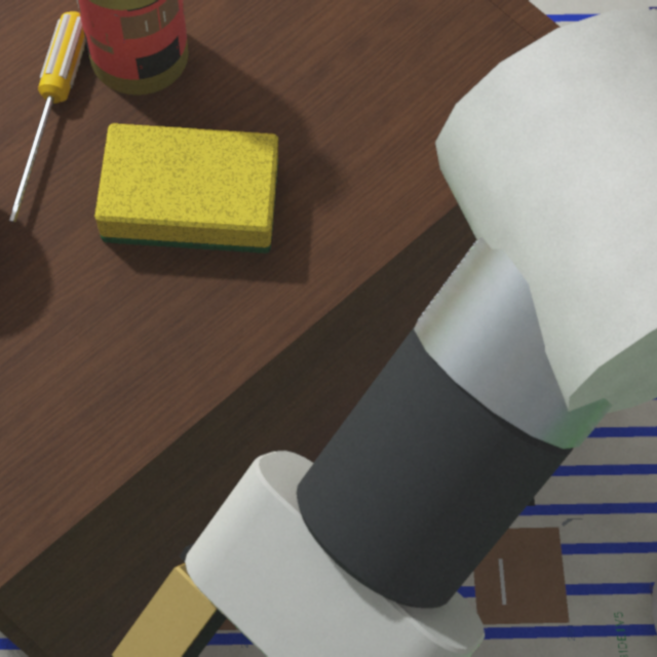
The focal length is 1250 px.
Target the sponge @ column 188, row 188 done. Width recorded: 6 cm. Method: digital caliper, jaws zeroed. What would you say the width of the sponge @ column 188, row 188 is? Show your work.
Real size = 6.0 cm (from the question)
No estimate is needed, so the answer is 6.0 cm.
